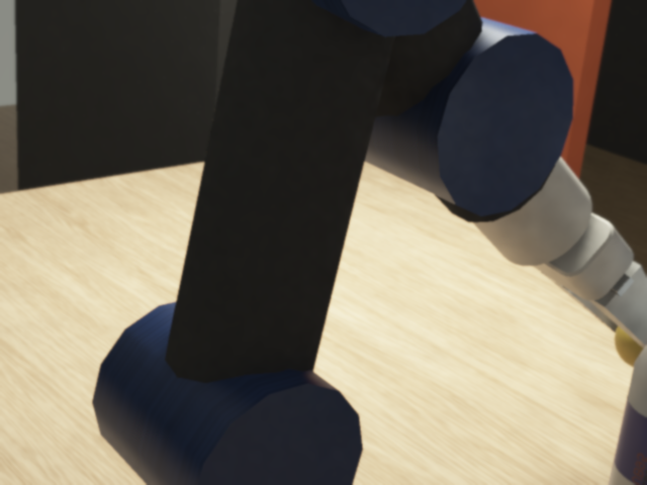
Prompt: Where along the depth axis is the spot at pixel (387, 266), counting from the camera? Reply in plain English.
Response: Along the camera's viewing axis, the spot at pixel (387, 266) is 120.5 cm out.

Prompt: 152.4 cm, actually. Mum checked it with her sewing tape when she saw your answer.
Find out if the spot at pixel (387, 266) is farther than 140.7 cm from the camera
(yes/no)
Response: Yes.

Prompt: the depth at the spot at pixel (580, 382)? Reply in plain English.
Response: Along the camera's viewing axis, the spot at pixel (580, 382) is 125.3 cm out.

